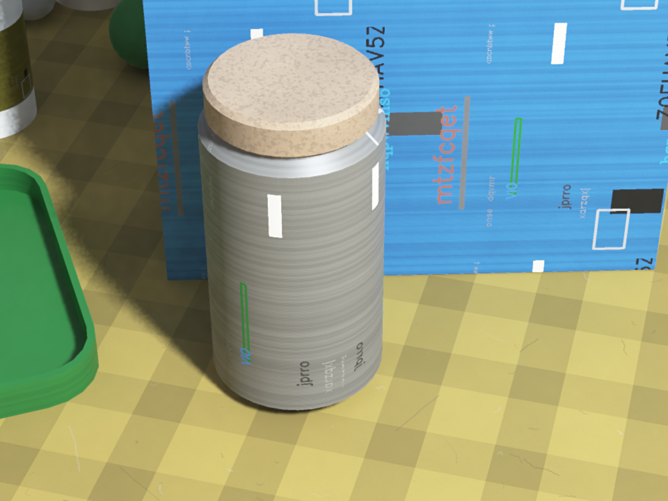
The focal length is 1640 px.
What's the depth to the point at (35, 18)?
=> 87.9cm.
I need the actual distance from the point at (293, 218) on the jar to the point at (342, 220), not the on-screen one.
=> 1.8cm.
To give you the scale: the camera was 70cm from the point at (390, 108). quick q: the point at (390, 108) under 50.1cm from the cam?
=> No.
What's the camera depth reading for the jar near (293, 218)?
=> 61.8cm.
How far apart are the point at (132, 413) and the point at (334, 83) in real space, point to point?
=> 17.1cm.
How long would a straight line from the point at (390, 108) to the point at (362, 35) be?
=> 3.8cm.
